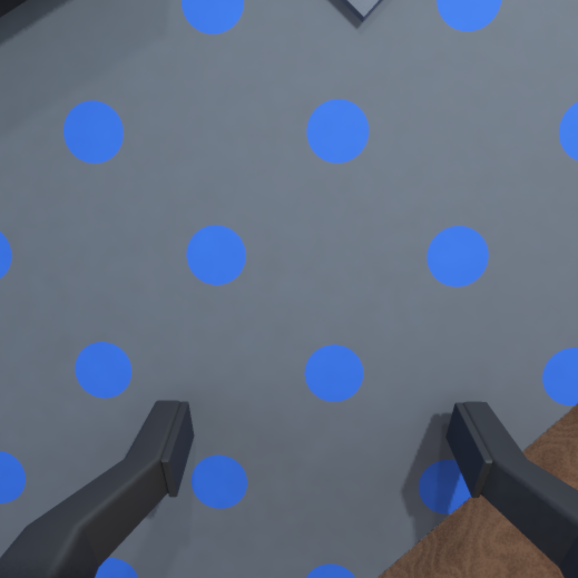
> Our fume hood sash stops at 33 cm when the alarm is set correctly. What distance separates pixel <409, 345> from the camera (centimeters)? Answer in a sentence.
Its depth is about 13.5cm.
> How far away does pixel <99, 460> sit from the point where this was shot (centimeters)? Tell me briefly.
Close to 14.4cm.
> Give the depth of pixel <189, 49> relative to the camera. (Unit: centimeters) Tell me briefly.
12.9cm, roughly.
